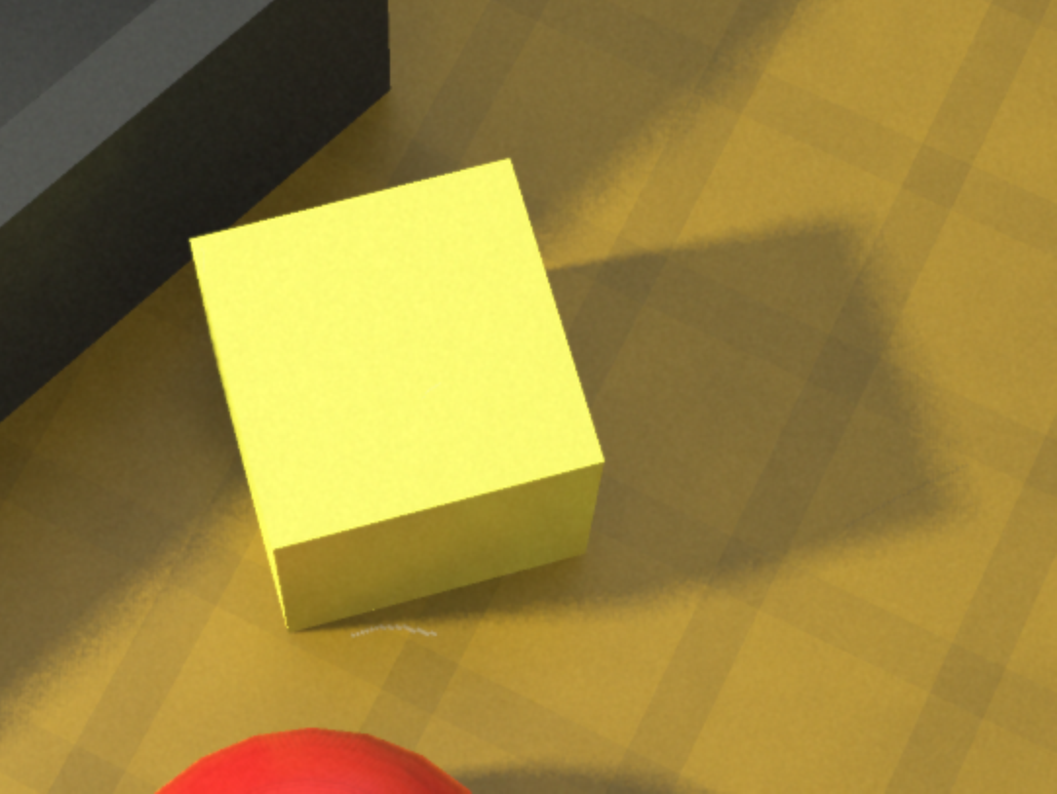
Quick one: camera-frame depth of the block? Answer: 469 millimetres.
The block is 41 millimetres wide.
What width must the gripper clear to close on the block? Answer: 41 millimetres.
